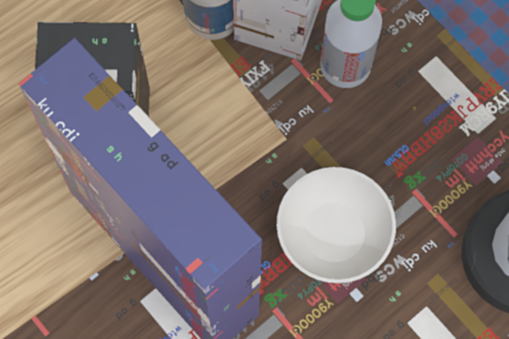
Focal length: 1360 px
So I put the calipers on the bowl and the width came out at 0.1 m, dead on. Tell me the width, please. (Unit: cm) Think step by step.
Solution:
Real size = 10.0 cm (from the question)
So the width is 10.0 cm.
